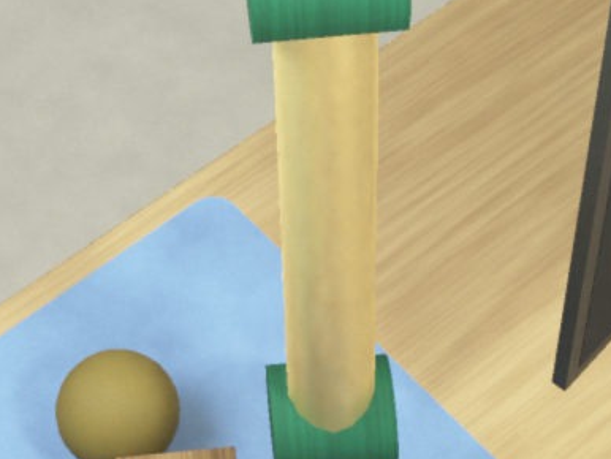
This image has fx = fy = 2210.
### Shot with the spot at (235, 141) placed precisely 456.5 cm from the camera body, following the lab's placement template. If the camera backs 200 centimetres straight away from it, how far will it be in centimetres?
656.5

